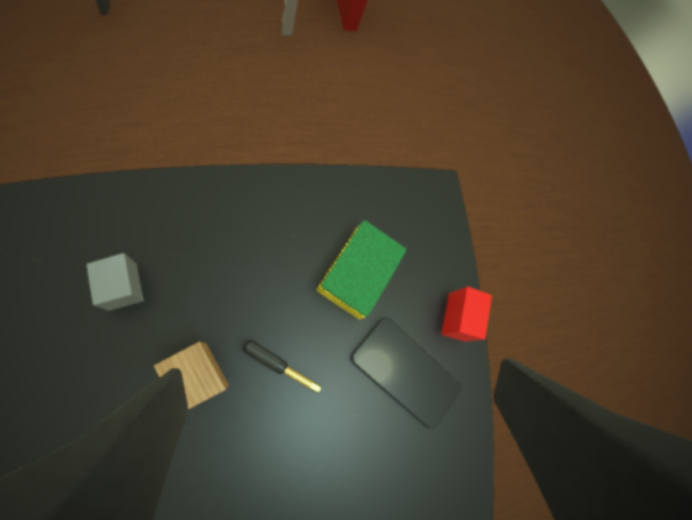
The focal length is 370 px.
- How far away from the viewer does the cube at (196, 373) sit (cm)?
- It's about 31.7cm away.
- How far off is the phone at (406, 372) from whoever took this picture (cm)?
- 41.4cm or so.
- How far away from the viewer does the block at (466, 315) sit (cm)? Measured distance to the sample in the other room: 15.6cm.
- Close to 41.2cm.
